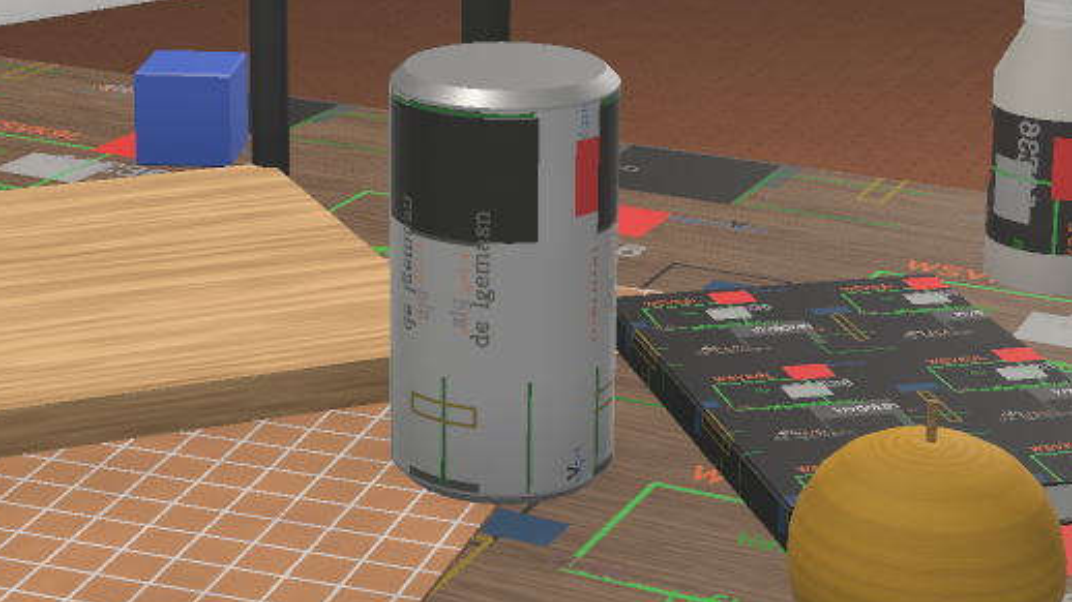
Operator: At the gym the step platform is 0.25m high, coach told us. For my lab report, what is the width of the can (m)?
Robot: 0.064m
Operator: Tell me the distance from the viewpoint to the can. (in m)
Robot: 0.666m
